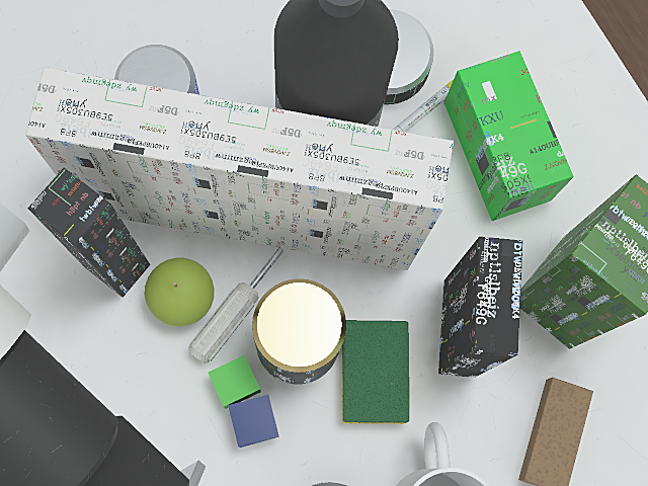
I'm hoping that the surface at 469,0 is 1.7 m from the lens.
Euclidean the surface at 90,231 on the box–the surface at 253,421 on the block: 0.232 m.
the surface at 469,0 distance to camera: 0.955 m.
